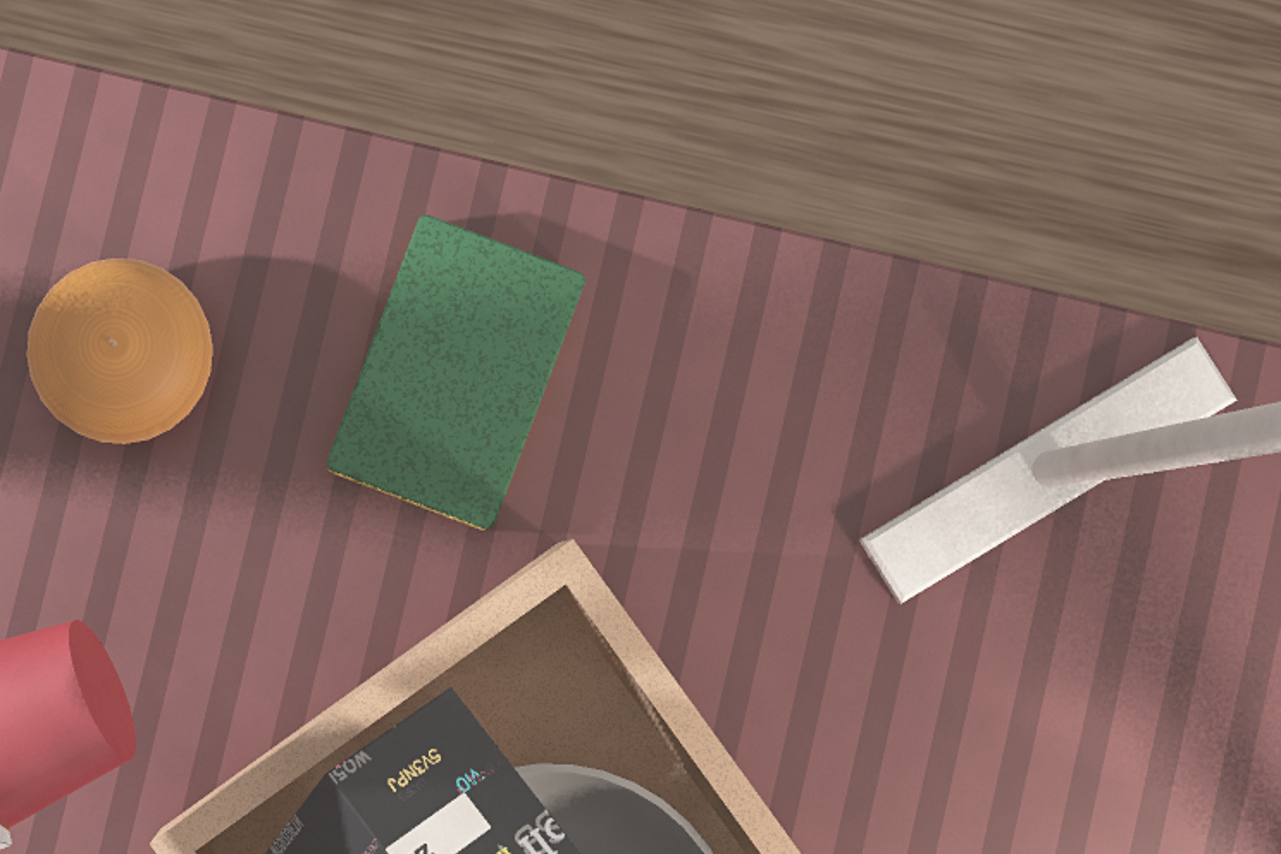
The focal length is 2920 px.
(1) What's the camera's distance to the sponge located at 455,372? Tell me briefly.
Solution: It's about 117.8 cm away.
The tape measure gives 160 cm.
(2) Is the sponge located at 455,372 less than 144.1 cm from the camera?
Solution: no
